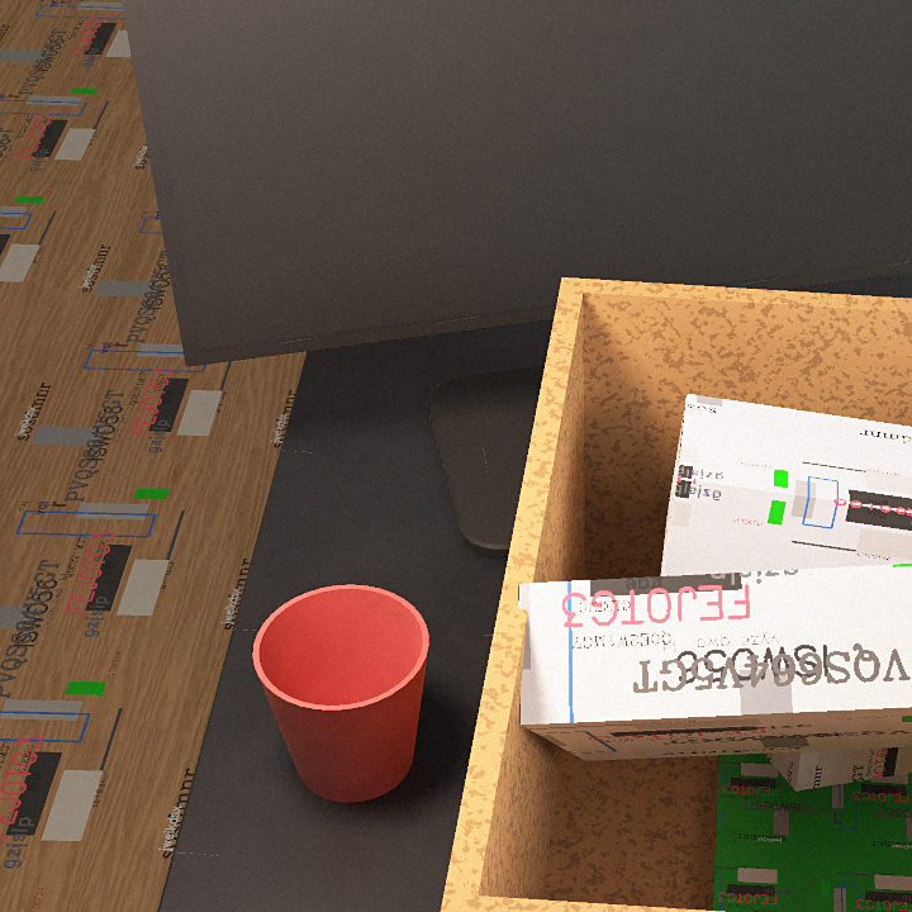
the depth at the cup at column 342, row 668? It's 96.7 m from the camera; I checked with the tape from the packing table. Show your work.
96.7 m can't be right, so I'll go by the picture.
Physical size ≈ 8.3 cm
Endpoints: (278, 721), (425, 660)
Apparent size = √((425 - 278)² + (721 - 660)²) = 159 px
Focal length ≈ 1910 px
Distance = focal length · physical size / apparent size = 1910 · 8.3 / 159 = 99.7 cm
